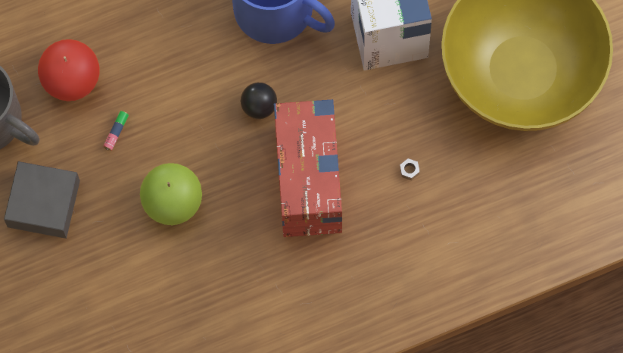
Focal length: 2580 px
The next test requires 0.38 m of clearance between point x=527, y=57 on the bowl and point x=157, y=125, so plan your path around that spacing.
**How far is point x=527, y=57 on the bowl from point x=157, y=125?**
about 0.41 m

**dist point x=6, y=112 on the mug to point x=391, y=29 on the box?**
about 0.42 m

